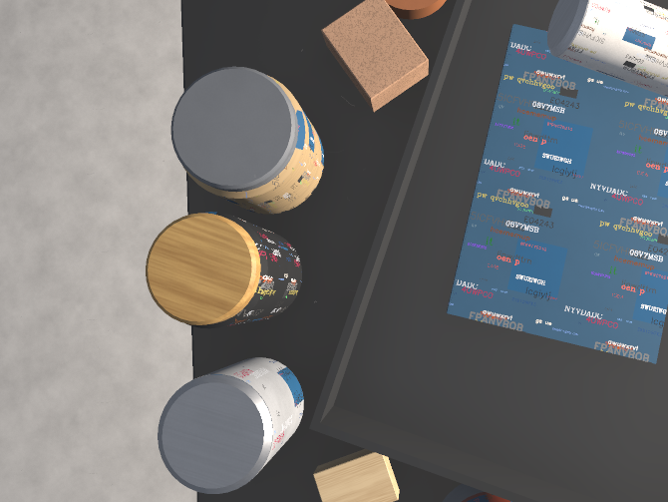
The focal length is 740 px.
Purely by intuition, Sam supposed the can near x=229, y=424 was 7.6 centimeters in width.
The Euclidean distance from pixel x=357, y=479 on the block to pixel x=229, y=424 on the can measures 12.7 centimeters.
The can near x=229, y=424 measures 6.4 centimeters across.
